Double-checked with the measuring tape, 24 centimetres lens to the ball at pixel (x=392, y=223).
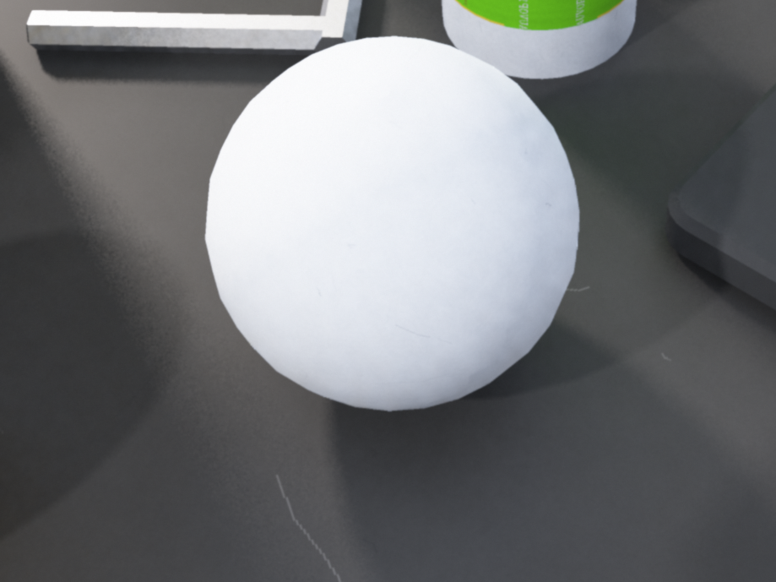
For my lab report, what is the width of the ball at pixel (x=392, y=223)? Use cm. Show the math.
Depth = 24.0 cm (given)
Opposite edges: (223, 147), (561, 300)
Size in the image = √((561 - 223)² + (300 - 147)²) = 371 px
Focal length ≈ 1400 px
Physical size = depth × size in the image / focal length = 24.0 × 371 / 1400 = 6.4 cm
